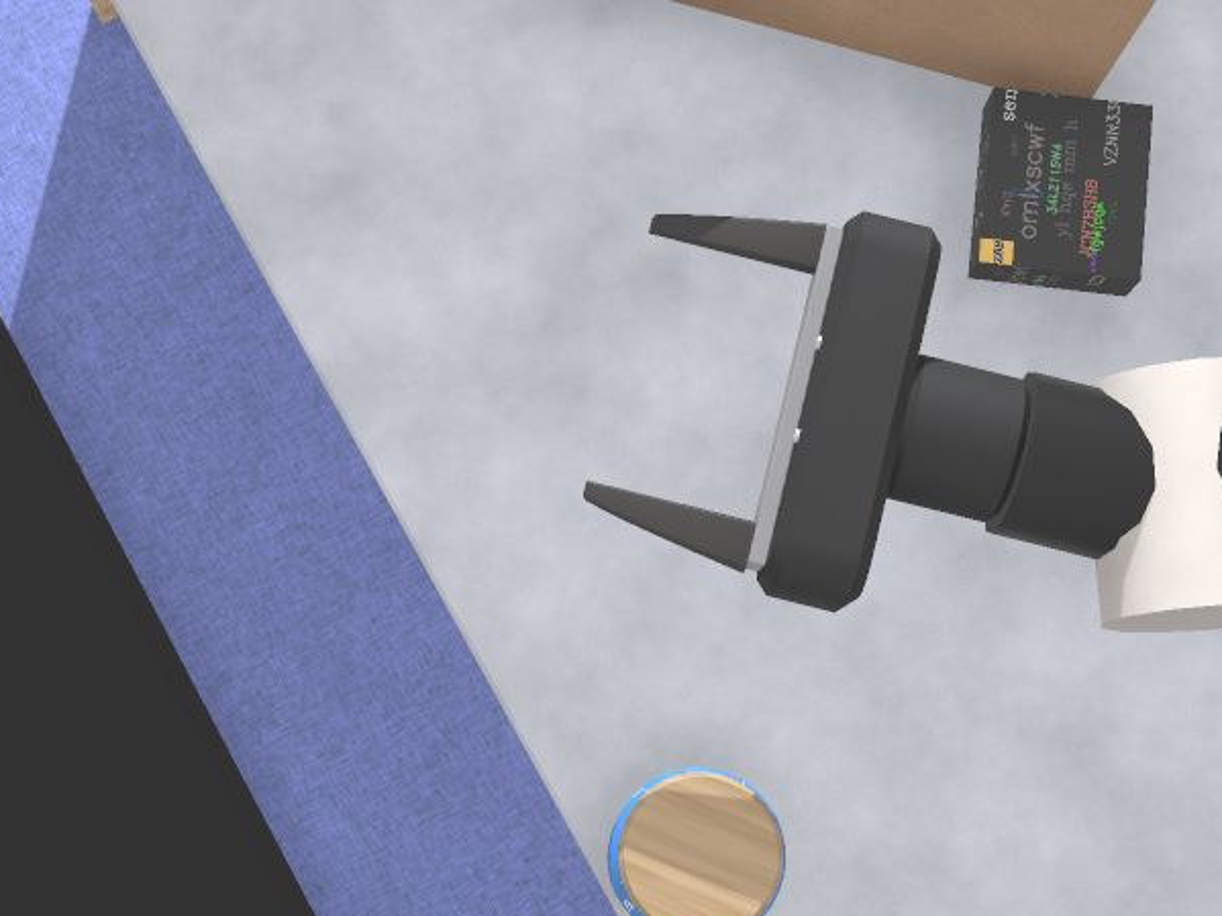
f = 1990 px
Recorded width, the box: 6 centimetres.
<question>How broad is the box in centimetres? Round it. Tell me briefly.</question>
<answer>According to the information above, 6 centimetres.</answer>
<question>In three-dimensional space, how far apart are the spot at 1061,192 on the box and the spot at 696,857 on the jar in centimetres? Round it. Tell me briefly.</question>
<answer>It comes to 28 centimetres.</answer>
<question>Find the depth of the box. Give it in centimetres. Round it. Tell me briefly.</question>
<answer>The camera is 72 centimetres from the box.</answer>
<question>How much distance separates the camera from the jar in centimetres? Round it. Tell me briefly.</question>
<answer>60 centimetres from the camera.</answer>
